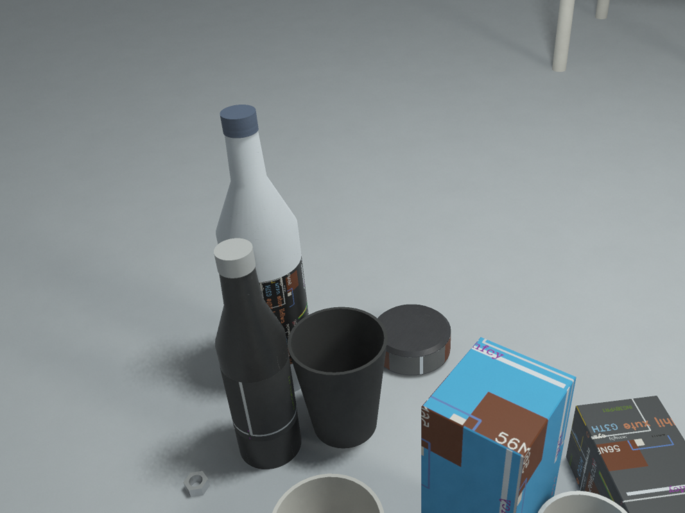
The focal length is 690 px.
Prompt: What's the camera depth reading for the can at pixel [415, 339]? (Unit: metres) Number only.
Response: 0.725

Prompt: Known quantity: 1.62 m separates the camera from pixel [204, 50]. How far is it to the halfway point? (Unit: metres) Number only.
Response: 0.81

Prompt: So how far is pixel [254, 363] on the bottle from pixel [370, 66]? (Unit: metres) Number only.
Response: 1.048

